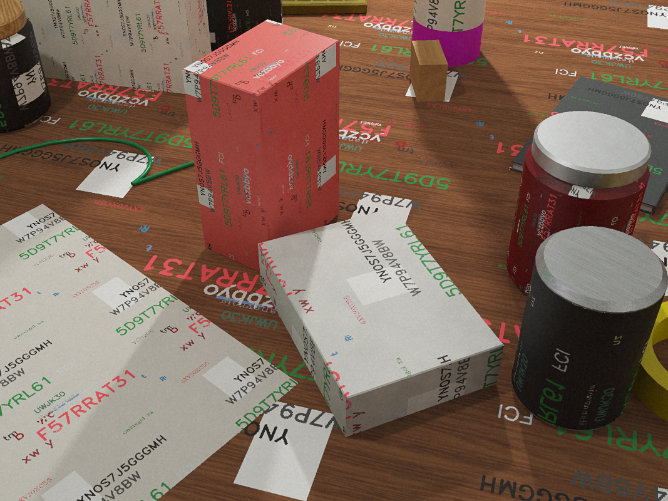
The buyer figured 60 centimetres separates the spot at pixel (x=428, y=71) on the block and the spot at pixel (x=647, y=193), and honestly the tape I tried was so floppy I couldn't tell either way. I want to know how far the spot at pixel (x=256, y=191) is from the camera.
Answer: 58 centimetres.
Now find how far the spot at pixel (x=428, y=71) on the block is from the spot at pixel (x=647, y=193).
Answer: 24 centimetres.
